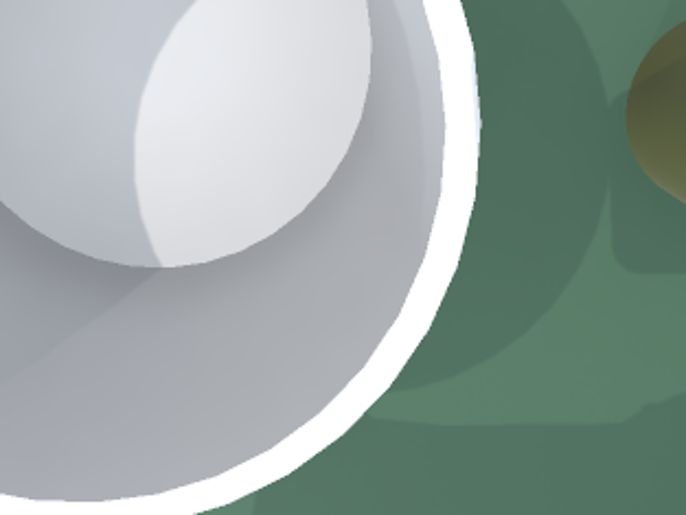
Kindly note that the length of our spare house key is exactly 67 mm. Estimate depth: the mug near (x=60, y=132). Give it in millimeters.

The mug near (x=60, y=132) is at a depth of 211 mm.

